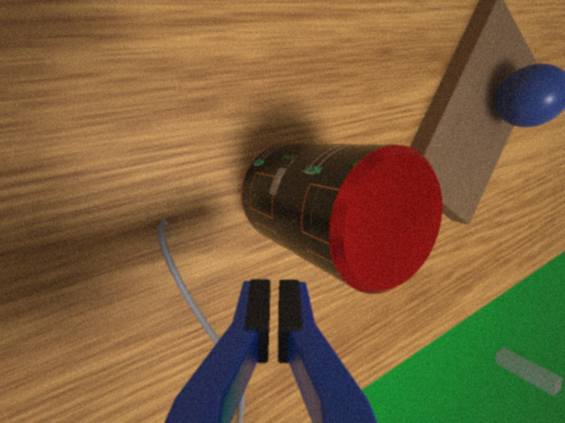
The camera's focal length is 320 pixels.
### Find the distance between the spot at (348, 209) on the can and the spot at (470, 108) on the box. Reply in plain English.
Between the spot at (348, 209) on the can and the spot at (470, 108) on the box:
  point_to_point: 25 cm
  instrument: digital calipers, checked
Measured point to point, the spot at (348, 209) on the can and the spot at (470, 108) on the box are 25 cm apart.

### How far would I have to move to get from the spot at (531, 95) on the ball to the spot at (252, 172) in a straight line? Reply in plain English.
The Euclidean distance from the spot at (531, 95) on the ball to the spot at (252, 172) measures 26.1 cm.

